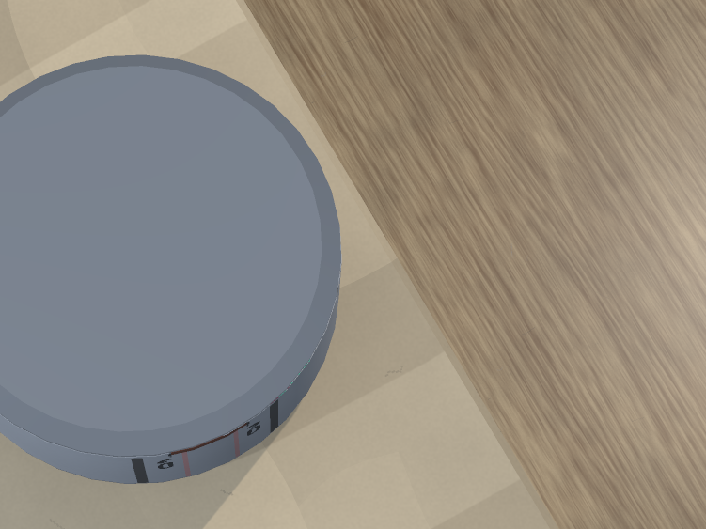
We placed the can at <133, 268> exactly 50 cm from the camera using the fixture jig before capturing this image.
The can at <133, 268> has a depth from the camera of 50 cm.
